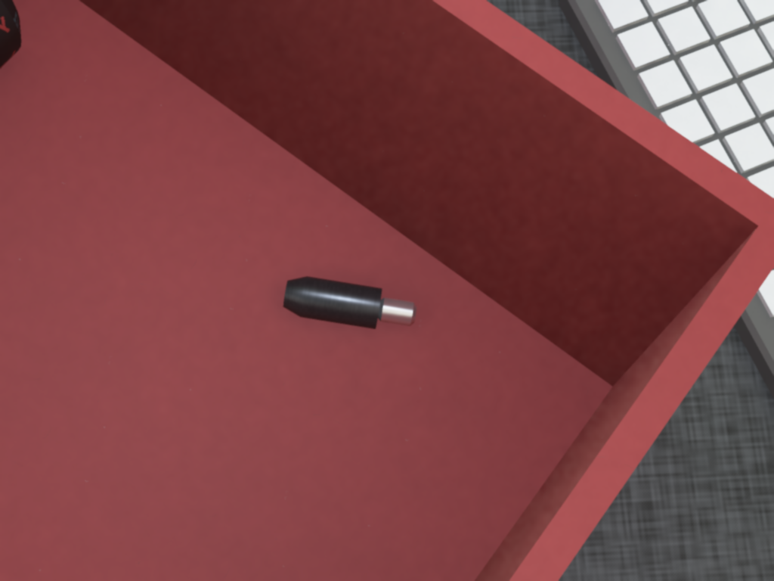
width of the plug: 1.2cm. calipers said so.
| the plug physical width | 1.2cm |
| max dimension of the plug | 3.9cm |
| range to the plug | 40.5cm |
